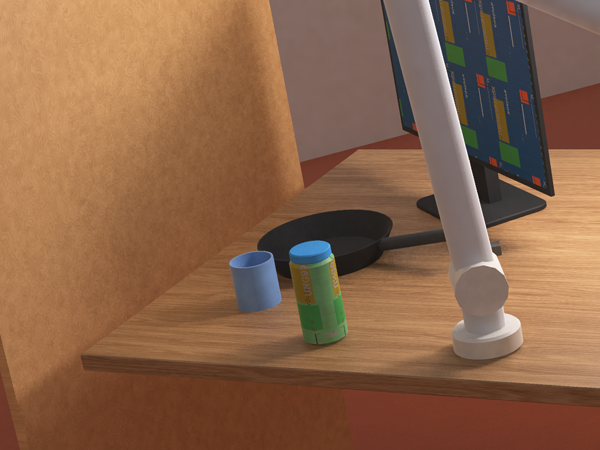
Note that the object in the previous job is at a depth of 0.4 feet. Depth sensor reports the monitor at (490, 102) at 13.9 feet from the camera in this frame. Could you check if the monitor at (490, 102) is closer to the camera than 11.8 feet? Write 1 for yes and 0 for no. 0
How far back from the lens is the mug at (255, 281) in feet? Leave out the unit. 13.4
